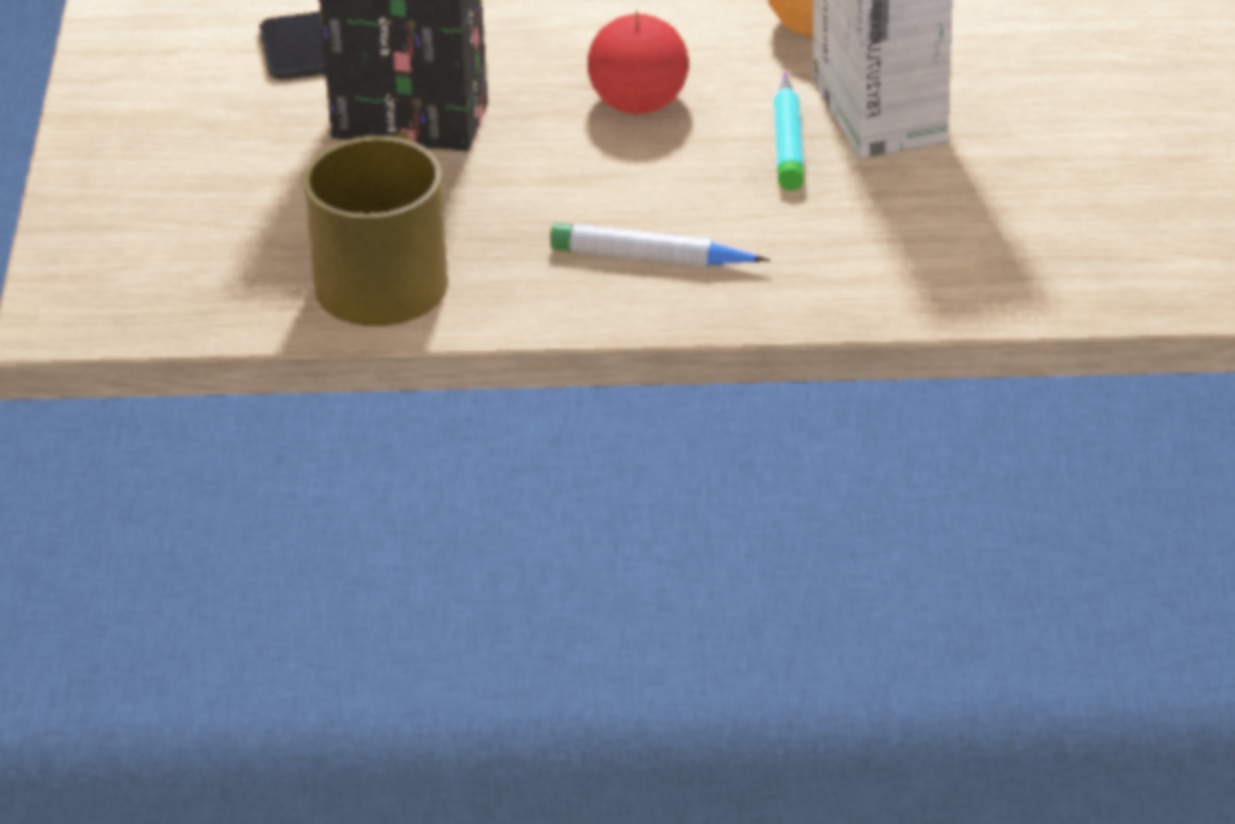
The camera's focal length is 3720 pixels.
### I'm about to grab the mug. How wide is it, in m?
~0.08 metres

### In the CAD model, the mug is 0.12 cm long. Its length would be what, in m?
About 0.12 metres, going by the photo. Is 0.12 cm a typo?

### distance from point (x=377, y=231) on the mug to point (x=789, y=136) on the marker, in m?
~0.3 metres

